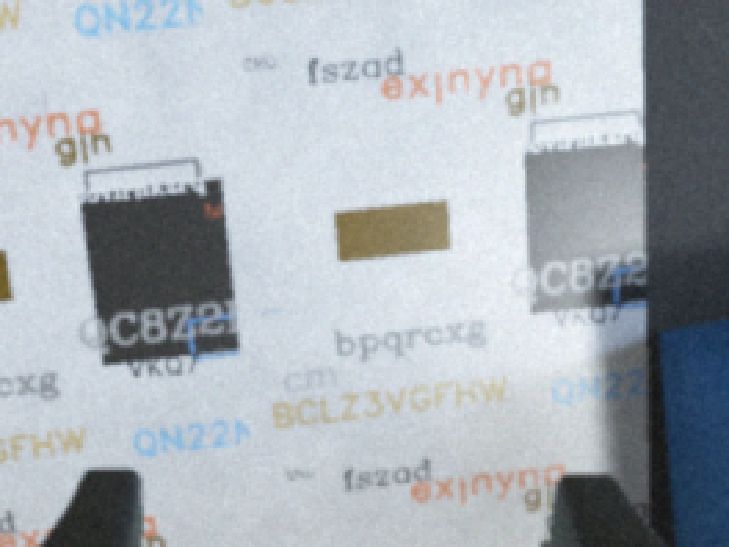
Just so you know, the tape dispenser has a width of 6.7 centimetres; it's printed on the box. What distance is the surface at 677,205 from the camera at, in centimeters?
36.2 centimetres.
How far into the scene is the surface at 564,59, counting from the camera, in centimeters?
34.3 centimetres.
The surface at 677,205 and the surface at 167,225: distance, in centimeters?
13.9 centimetres.
